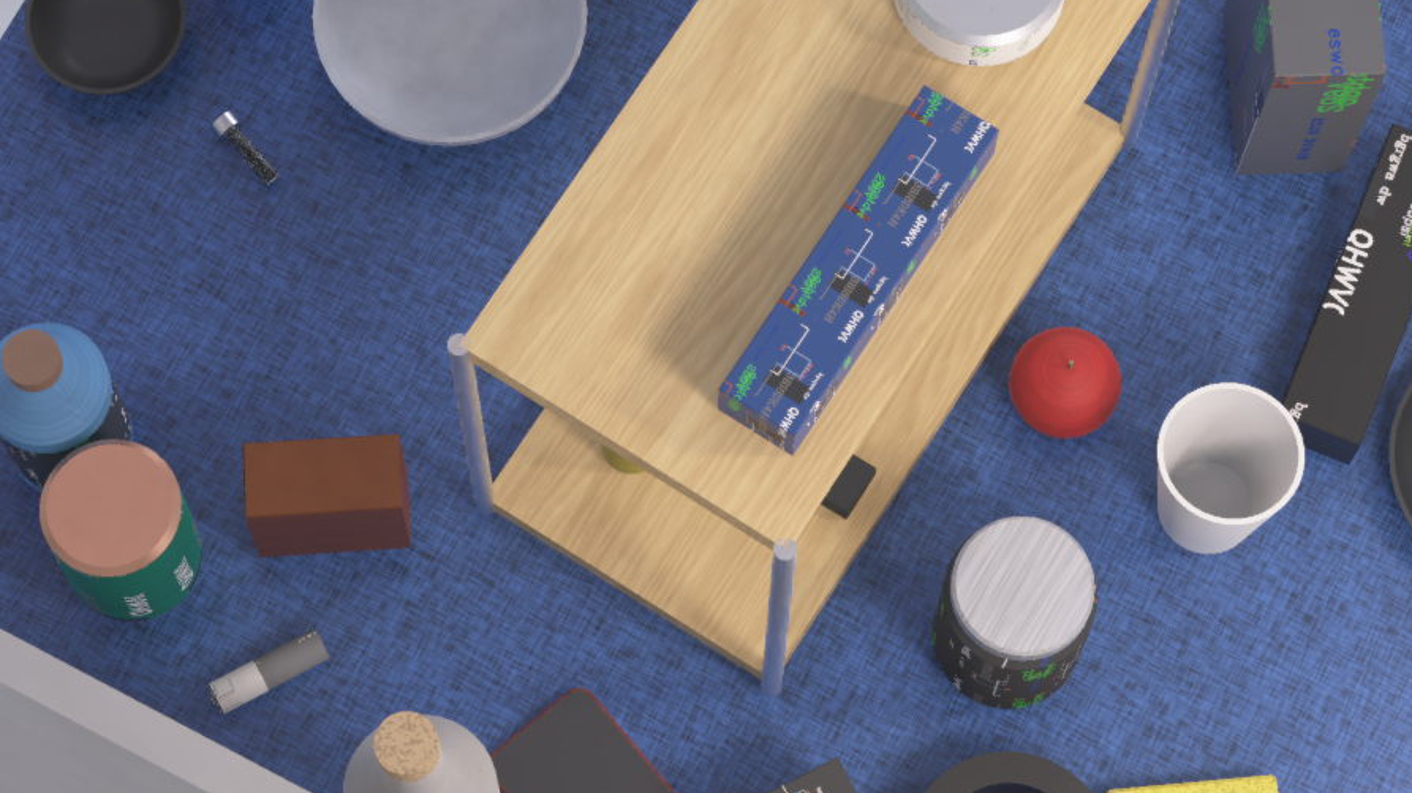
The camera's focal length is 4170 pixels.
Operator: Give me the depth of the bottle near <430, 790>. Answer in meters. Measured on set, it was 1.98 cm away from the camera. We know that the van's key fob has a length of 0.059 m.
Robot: It looks closer to 1.98 m, so I'd double-check that 1.98 cm.
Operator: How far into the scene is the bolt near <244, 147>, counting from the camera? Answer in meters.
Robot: 2.34 m
